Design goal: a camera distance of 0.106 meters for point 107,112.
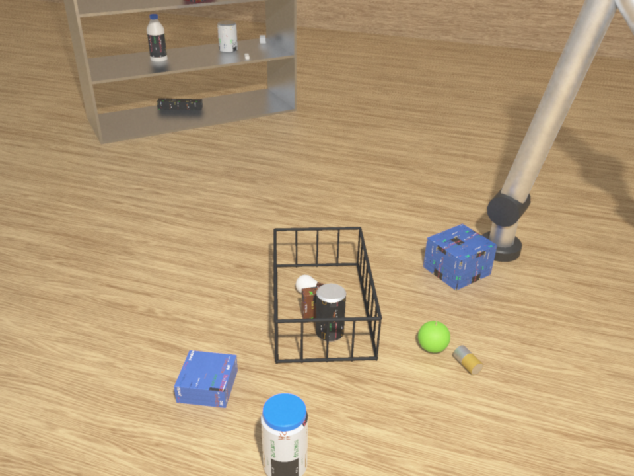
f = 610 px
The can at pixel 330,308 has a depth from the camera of 1.332 meters.
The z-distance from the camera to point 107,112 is 2.531 meters.
